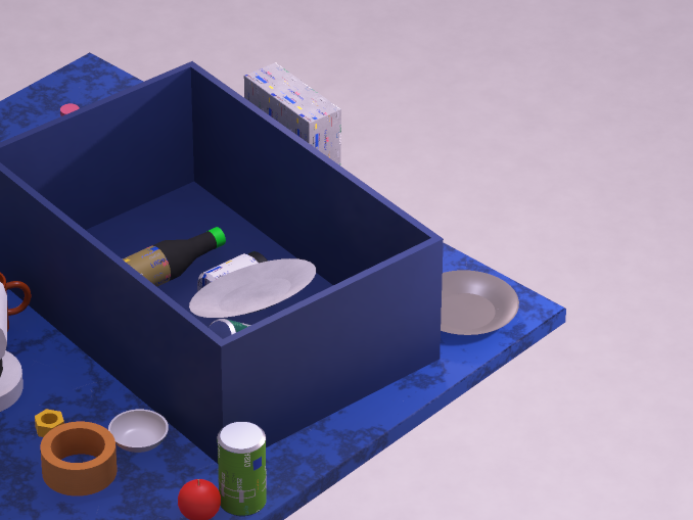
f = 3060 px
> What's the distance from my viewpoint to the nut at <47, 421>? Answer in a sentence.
The camera sees the nut at <47, 421> at a depth of 4.39 meters.
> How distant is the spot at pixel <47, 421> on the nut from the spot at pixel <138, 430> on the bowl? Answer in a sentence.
From the spot at pixel <138, 430> on the bowl to the spot at pixel <47, 421> on the nut it is 0.13 meters.
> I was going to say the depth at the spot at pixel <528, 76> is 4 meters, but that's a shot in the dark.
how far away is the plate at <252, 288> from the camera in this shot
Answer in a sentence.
Relative to the camera, the plate at <252, 288> sits at a depth of 4.5 meters.
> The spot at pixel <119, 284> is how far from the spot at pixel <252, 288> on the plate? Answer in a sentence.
Going straight from the spot at pixel <252, 288> on the plate to the spot at pixel <119, 284> covers 0.24 meters.
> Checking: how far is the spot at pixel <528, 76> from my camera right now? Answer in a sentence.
The camera sees the spot at pixel <528, 76> at a depth of 6.68 meters.
